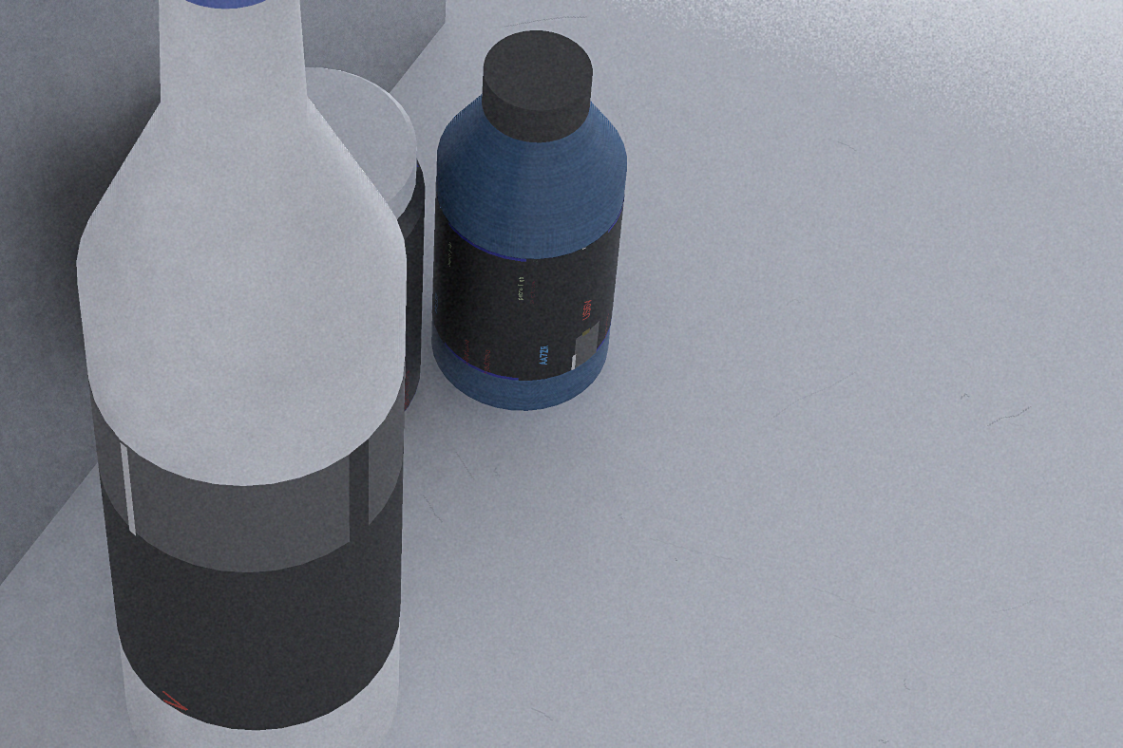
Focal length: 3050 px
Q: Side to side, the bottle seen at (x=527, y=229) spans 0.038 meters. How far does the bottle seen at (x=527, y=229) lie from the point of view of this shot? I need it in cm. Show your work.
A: Real size = 3.8 cm, as given
Endpoints: (435, 216), (620, 224)
Apparent size = sqrt((620 - 435)^2 + (224 - 216)^2) = 185 px
Distance from the camera = focal length * real size / apparent size = 3050 * 3.8 / 185 = 62.6 cm
